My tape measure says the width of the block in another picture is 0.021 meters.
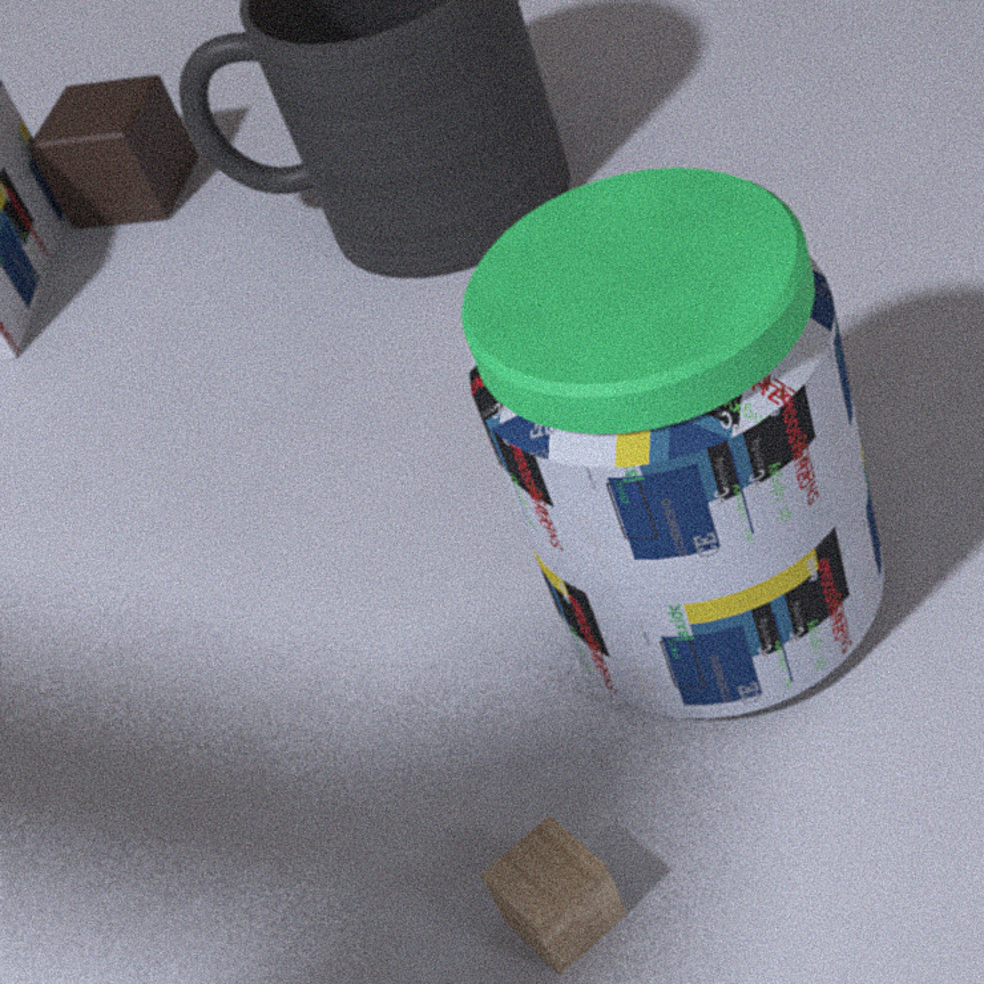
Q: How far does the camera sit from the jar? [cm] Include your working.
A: Actual size ≈ 8.5 cm
Endpoints: (517, 507), (848, 379)
Apparent size = √((848 − 517)² + (507 − 379)²) = 355 px
Focal length ≈ 1770 px
Depth = focal length × actual size / apparent size = 1770 × 8.5 / 355 = 42.4 cm
